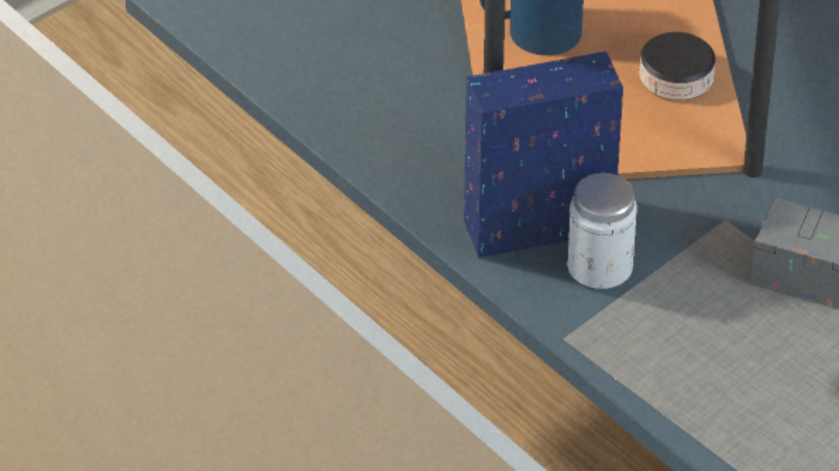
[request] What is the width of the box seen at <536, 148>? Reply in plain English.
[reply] Close to 16 centimetres.
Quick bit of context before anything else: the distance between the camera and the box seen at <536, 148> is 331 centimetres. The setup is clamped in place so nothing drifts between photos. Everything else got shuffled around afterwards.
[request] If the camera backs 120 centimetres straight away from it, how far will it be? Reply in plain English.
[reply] That would be 451 centimetres.
